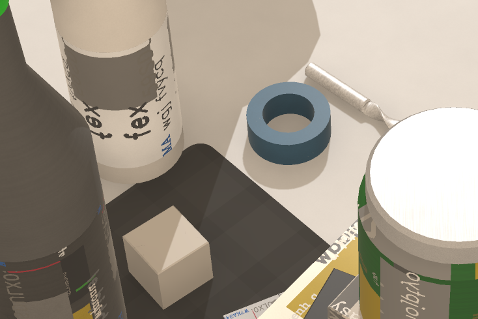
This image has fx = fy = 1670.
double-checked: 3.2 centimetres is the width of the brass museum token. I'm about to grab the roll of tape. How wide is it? 5.1 centimetres.
